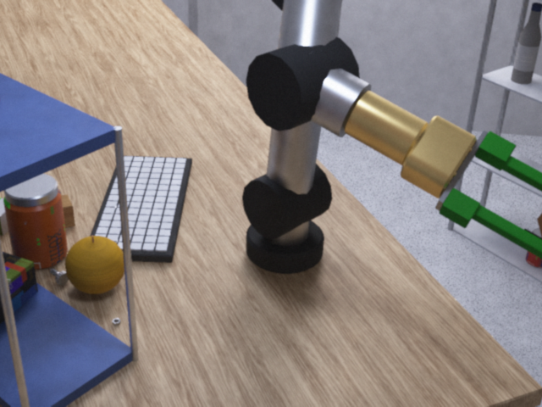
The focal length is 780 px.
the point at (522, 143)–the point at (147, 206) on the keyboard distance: 232.9 cm
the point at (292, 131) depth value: 102.2 cm
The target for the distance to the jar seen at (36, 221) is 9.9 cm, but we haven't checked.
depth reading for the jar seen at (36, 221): 106.7 cm
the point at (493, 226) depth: 81 cm
